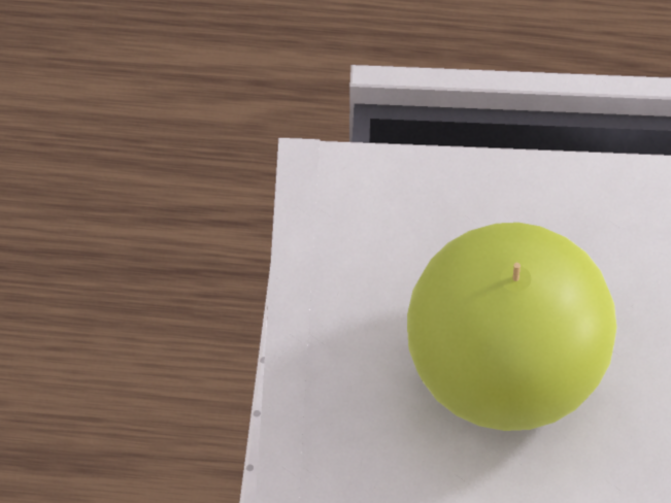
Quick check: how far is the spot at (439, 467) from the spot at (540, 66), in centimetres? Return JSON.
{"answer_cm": 166}
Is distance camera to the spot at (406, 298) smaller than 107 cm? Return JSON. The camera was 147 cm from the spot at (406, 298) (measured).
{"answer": false}
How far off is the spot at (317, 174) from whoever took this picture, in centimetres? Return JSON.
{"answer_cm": 150}
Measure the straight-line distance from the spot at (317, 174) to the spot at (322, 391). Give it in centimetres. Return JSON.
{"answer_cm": 10}
